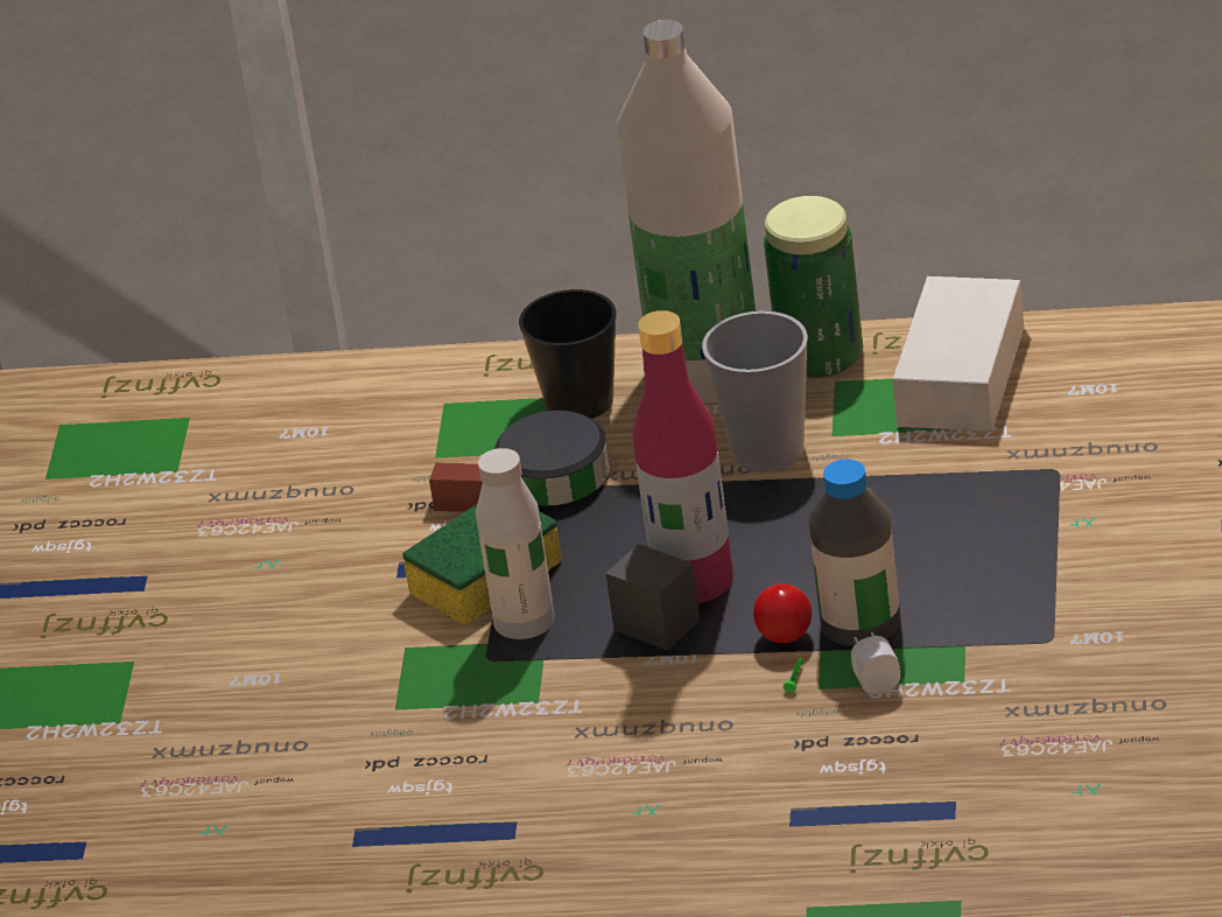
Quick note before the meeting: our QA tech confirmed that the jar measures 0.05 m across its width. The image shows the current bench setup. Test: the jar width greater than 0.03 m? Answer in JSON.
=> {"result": true}
